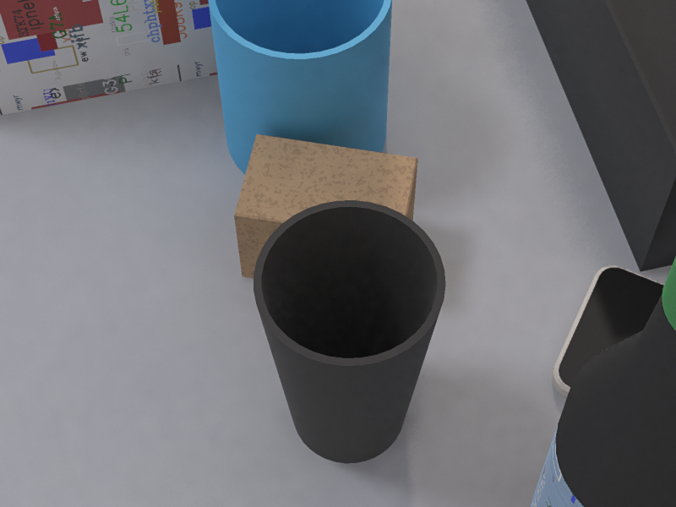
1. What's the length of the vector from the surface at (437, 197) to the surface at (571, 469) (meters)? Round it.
0.23
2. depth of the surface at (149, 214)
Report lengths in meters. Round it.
0.62
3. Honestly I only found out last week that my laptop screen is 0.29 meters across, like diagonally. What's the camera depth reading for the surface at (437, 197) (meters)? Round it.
0.63
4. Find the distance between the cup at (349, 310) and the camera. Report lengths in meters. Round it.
0.54
